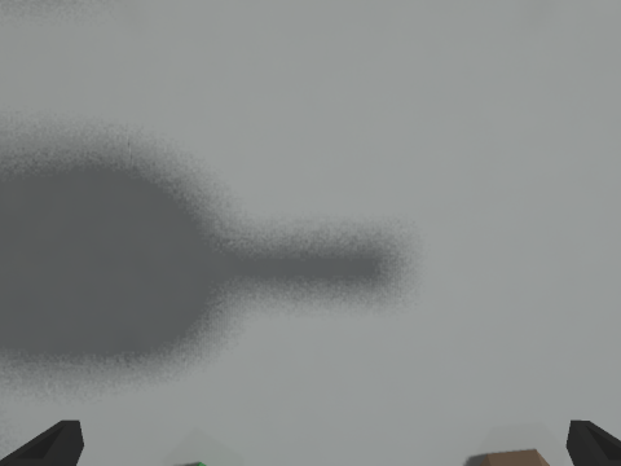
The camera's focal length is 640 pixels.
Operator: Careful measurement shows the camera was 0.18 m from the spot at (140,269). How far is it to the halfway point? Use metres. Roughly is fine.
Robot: 0.09 m
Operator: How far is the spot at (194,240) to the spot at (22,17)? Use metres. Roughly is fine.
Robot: 0.07 m
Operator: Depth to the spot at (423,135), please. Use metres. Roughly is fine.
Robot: 0.16 m
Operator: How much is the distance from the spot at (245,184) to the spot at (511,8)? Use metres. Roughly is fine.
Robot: 0.08 m
